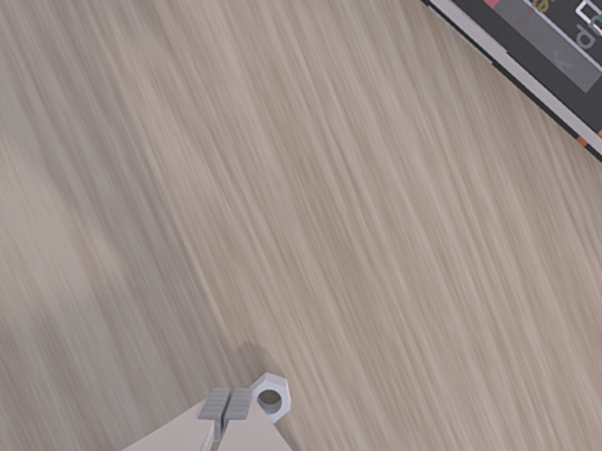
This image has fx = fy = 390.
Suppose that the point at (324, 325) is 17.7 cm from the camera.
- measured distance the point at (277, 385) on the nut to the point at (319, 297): 4.2 cm
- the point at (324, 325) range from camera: 17.7 cm
